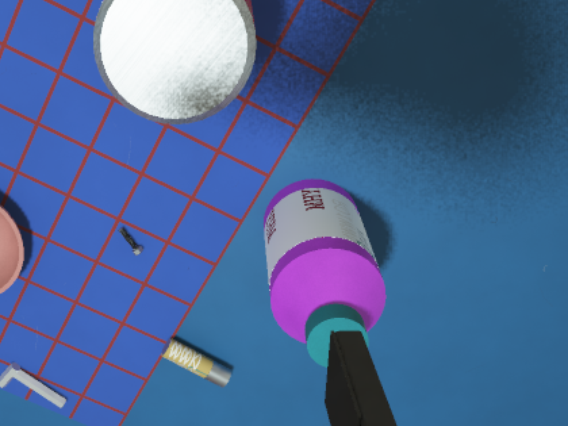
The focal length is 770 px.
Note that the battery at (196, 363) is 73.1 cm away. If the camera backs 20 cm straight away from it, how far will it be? 93.1 cm.
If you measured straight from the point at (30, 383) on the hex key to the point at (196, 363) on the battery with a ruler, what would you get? 17 cm.
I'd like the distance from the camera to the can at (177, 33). 47.1 cm.
